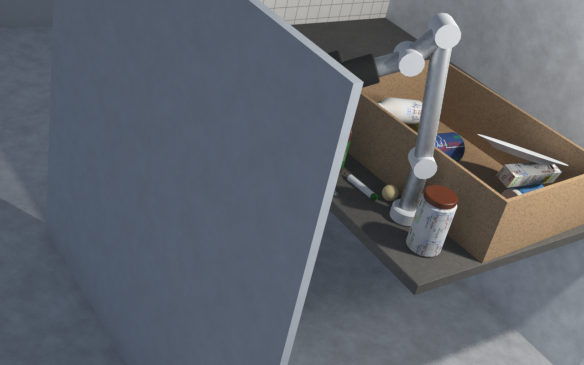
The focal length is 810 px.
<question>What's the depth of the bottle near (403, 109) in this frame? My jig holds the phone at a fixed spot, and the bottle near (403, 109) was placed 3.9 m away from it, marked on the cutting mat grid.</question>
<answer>The range from the camera to the bottle near (403, 109) is 3.9 m.</answer>
